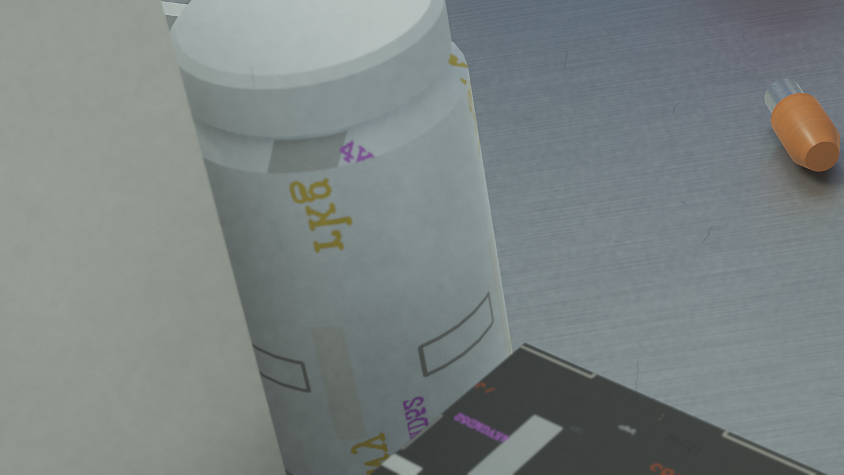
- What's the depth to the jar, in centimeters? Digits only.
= 36
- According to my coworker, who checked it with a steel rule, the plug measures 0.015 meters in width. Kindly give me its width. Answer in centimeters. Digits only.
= 1.5
